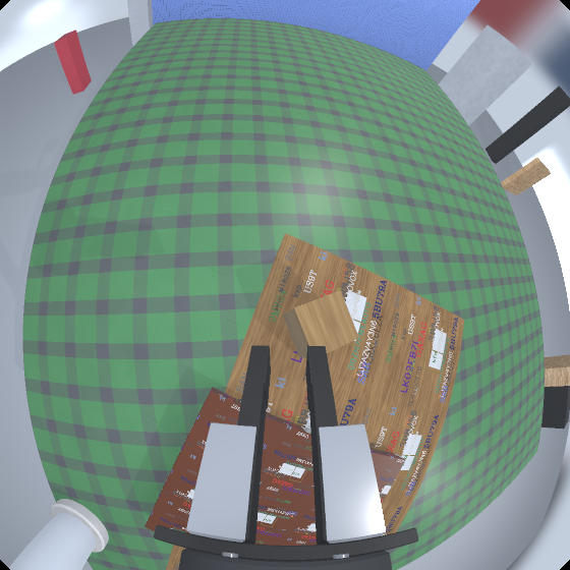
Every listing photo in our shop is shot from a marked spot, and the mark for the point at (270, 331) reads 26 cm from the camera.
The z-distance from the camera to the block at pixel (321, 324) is 22 cm.
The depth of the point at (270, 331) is 26 cm.
